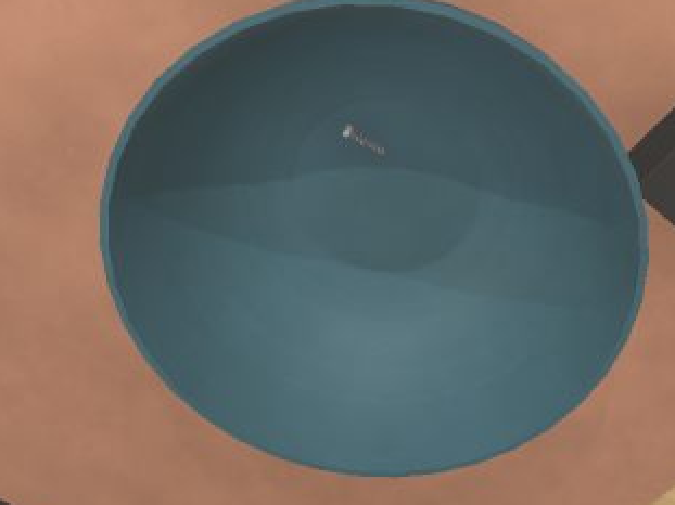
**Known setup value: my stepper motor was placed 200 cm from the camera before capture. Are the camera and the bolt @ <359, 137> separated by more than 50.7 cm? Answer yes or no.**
no

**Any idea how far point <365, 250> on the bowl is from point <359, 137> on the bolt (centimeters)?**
5.4 cm

